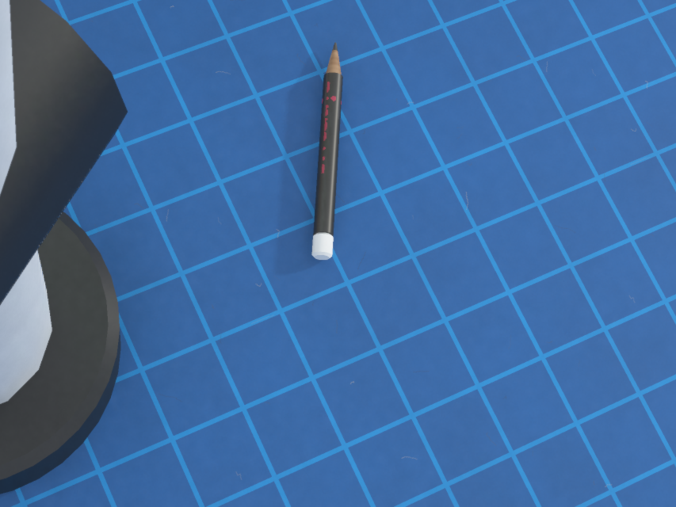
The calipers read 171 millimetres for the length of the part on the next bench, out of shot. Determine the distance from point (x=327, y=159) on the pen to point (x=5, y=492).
A string stretched from point (x=327, y=159) on the pen to point (x=5, y=492) would measure 178 millimetres.

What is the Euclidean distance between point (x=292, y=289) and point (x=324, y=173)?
Between point (x=292, y=289) and point (x=324, y=173), the distance is 49 millimetres.

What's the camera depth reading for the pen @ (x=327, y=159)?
The depth of the pen @ (x=327, y=159) is 560 millimetres.

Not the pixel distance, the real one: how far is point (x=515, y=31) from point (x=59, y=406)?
Point (x=515, y=31) and point (x=59, y=406) are 254 millimetres apart.

